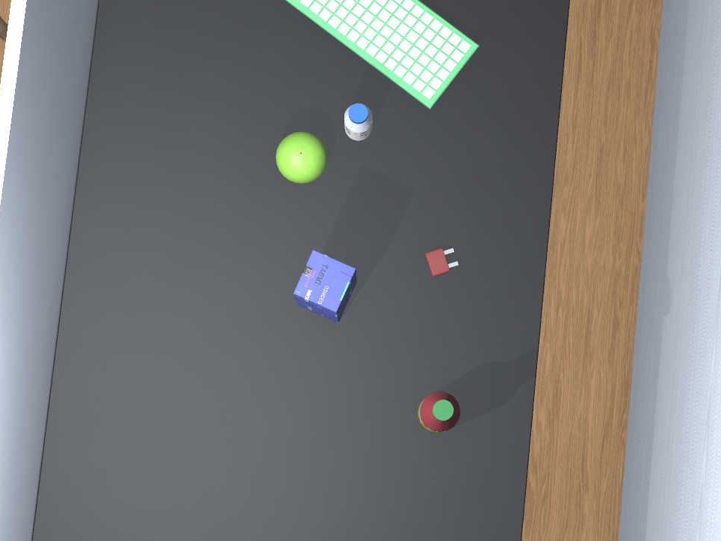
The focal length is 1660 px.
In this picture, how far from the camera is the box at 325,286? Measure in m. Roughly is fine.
It's roughly 2.4 m from the lens.
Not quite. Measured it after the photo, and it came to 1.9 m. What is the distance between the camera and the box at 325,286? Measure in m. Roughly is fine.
You said it's 1.9 m.
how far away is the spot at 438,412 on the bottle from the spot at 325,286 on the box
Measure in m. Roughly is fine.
Straight line: 0.2 m.
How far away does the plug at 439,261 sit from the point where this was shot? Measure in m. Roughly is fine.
The depth is 2 m.
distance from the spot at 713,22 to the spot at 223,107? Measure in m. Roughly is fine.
Straight line: 0.7 m.
